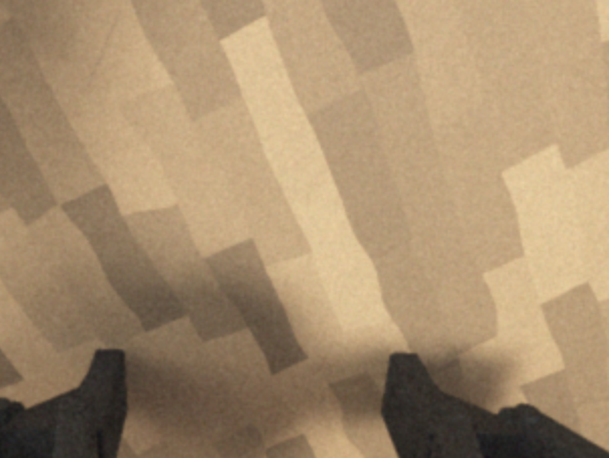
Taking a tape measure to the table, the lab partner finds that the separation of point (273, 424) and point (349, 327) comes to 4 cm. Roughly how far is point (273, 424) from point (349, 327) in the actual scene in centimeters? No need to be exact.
4 cm
